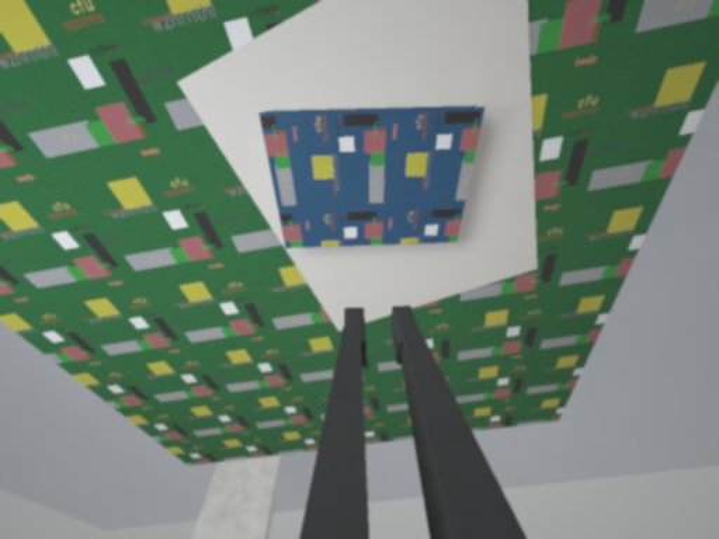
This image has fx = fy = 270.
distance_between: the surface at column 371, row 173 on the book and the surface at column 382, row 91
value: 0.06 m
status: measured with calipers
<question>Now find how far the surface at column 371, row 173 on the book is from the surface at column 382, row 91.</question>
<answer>It's 0.06 m, as stated.</answer>
